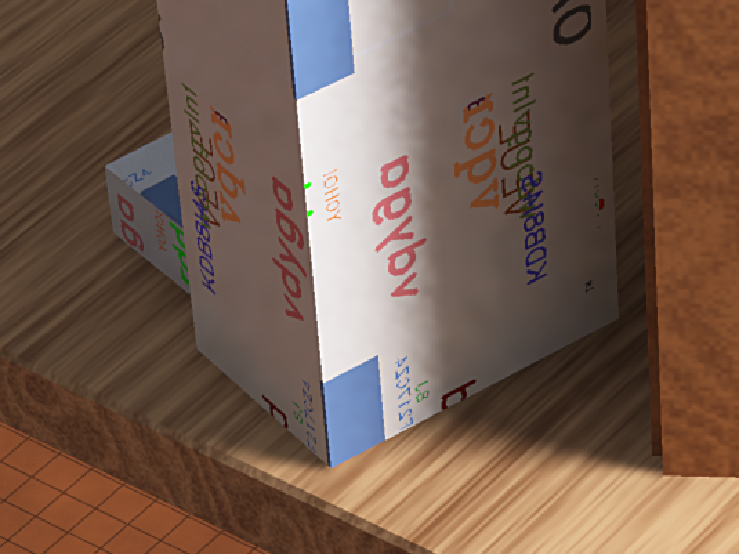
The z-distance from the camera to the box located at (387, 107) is 122.4 centimetres.
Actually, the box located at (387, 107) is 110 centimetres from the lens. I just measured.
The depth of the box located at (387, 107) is 110 centimetres.
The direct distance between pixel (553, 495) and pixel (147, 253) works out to 14 centimetres.
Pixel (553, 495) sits 114 centimetres from the camera.
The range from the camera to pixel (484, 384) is 117 centimetres.
